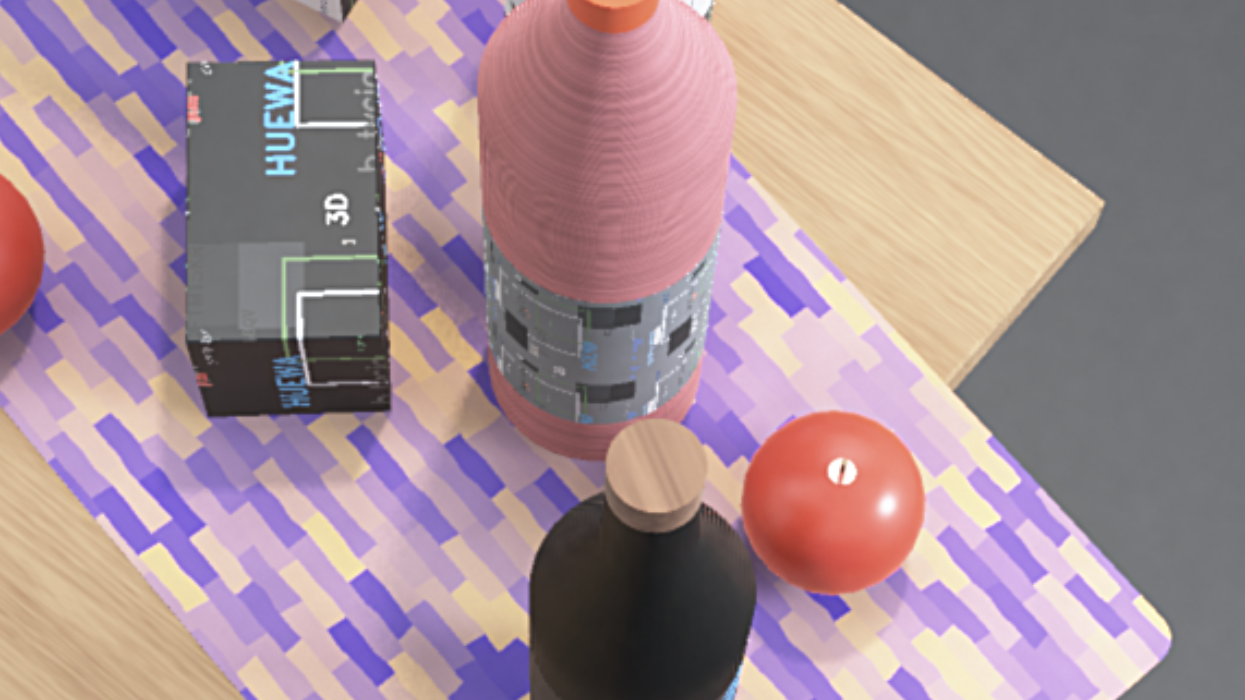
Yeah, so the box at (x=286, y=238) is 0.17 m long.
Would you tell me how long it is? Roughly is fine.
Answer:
0.17 m, as you mentioned.
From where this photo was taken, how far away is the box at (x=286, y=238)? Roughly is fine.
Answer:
1.28 m from the camera.
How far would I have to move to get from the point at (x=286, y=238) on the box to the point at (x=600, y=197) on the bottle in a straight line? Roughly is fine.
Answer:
0.25 m
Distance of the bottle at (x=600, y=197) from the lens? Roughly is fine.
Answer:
The camera is 1.1 m from the bottle at (x=600, y=197).
